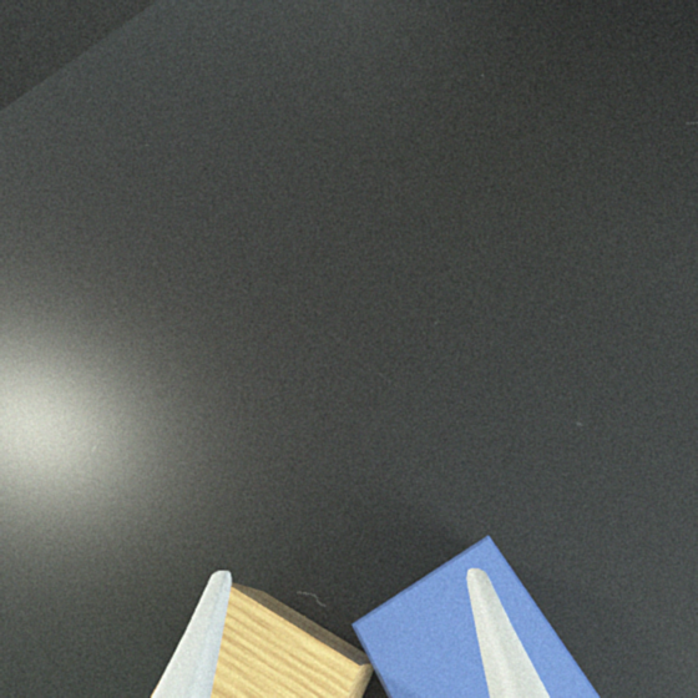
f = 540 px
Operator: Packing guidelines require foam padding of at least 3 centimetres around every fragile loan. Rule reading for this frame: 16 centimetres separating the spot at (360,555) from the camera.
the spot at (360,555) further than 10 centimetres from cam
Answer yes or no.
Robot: yes
